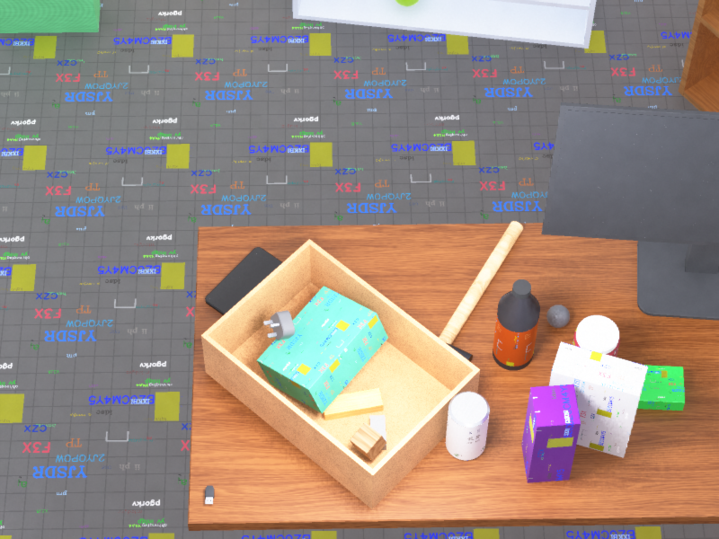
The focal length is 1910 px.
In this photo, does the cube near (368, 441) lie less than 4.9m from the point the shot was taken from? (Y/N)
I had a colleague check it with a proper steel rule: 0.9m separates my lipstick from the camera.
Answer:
Y
